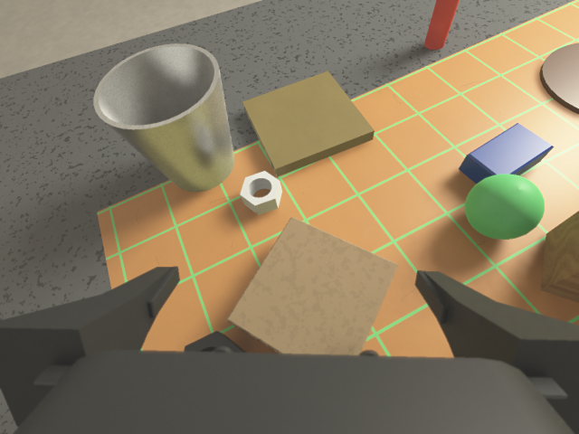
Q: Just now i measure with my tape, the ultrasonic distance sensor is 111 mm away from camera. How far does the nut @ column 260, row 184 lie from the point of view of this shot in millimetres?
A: 227 mm
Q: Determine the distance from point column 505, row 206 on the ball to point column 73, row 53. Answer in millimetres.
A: 2660 mm
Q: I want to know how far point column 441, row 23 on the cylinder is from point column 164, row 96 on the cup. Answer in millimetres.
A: 241 mm
